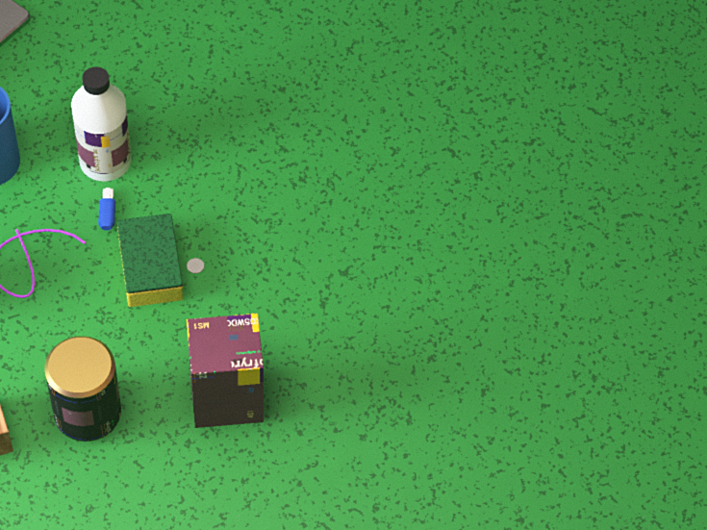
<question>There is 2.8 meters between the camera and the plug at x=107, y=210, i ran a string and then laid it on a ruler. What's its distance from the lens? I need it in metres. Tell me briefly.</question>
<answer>It's 2.8 meters away.</answer>
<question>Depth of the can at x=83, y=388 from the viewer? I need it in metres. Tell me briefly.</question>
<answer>2.51 meters from the camera.</answer>
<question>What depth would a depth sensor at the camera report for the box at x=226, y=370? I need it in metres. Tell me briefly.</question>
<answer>Depth: 2.51 meters.</answer>
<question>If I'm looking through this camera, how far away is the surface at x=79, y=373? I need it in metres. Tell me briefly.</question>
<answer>Depth: 2.52 meters.</answer>
